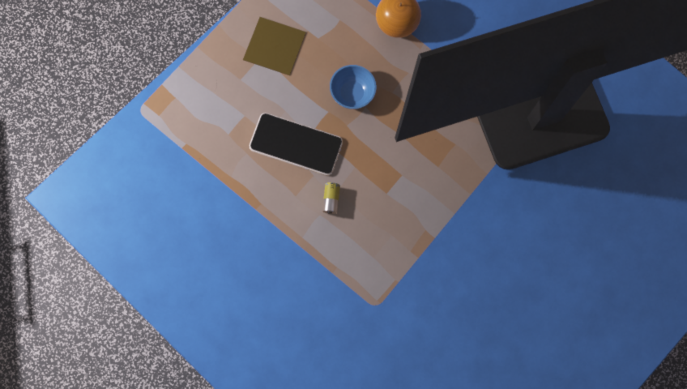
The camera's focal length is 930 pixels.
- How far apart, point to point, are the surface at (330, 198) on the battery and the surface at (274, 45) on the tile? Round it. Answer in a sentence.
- Going straight from the surface at (330, 198) on the battery to the surface at (274, 45) on the tile covers 1 ft.
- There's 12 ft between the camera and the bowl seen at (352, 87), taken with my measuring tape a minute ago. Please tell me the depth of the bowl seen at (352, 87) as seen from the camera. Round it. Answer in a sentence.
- The range from the camera to the bowl seen at (352, 87) is 12 ft.
